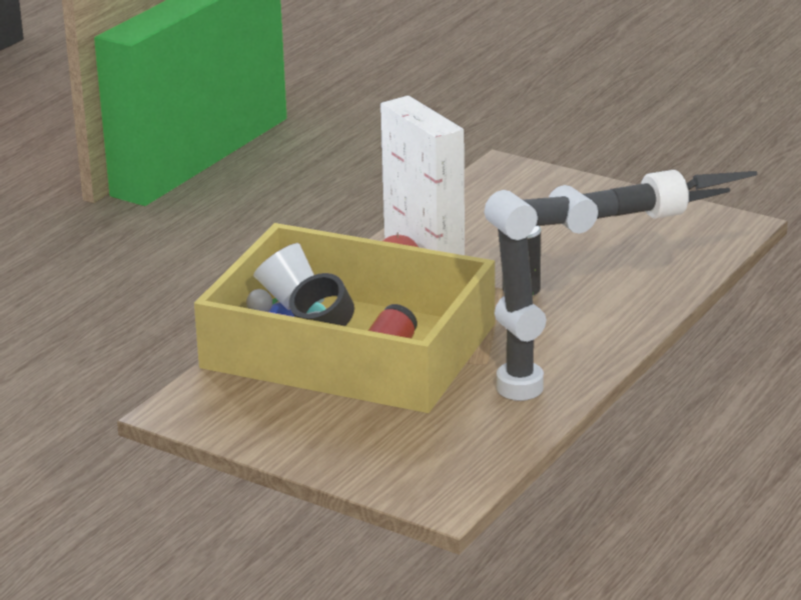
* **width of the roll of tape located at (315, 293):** 0.1m
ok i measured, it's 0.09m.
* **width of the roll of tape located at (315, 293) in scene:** 0.09m
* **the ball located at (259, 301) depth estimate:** 3.07m
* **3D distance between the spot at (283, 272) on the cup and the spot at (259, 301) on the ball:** 0.05m
